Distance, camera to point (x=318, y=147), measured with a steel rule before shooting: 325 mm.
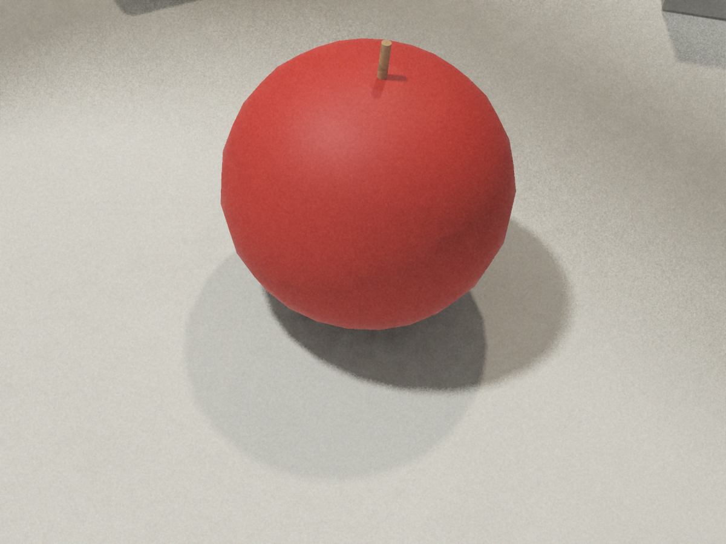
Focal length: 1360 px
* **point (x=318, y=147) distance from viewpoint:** 325 mm.
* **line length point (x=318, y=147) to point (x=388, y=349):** 69 mm.
